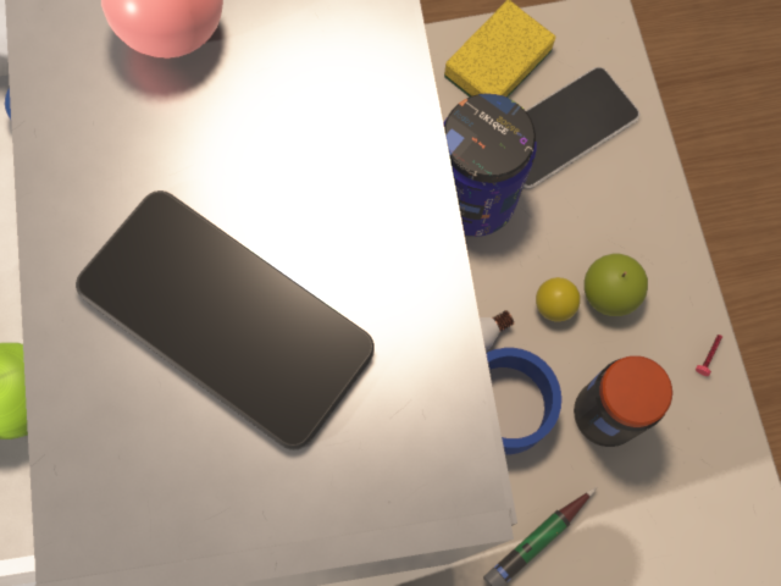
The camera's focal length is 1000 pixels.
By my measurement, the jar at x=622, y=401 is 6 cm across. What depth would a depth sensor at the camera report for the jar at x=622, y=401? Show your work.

Actual size ≈ 6.0 cm (your figure)
Endpoints: (598, 375), (648, 428)
Size in pixels = √((648 − 598)² + (428 − 375)²) = 73 px
Distance = focal length × actual size ÷ size in pixels = 1000 × 6.0 ÷ 73 = 82.2 cm
